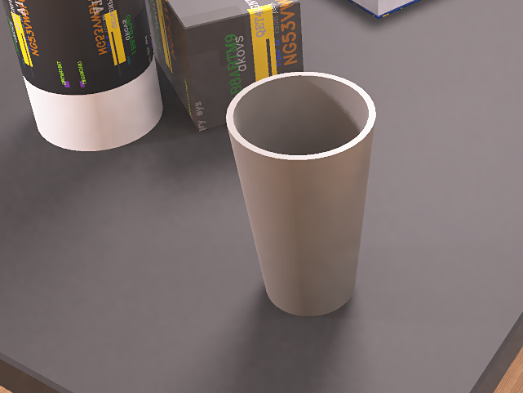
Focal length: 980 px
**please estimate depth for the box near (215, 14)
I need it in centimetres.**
About 55.6 cm.

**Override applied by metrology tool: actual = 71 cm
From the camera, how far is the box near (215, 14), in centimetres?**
According to the information above, 71 cm.

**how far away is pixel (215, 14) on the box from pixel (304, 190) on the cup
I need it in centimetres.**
23.5 cm

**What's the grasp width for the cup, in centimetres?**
7.2 cm

